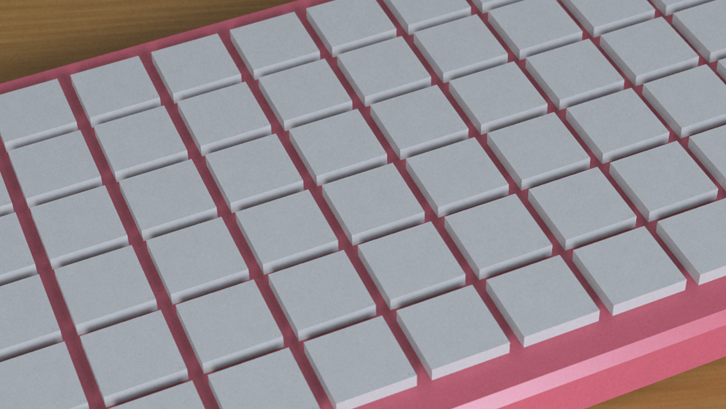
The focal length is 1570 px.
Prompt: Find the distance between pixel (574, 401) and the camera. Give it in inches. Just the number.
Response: 11.7

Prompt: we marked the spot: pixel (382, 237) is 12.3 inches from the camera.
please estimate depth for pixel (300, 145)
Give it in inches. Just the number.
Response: 13.1

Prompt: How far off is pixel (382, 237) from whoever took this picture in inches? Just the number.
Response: 12.3

